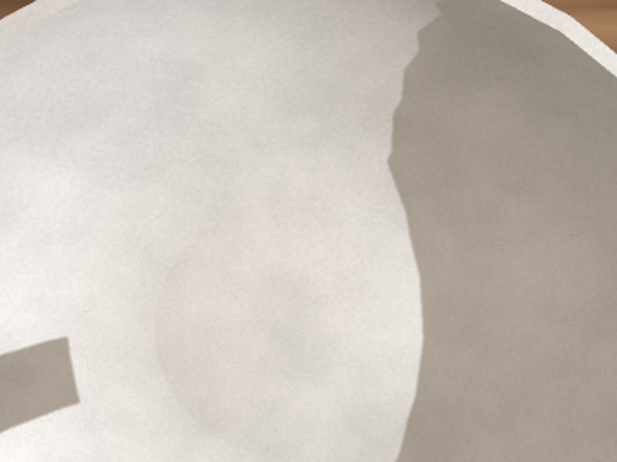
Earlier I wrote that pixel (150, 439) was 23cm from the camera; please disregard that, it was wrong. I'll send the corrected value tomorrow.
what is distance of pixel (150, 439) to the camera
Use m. 0.203
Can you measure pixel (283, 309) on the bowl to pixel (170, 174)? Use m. 0.046
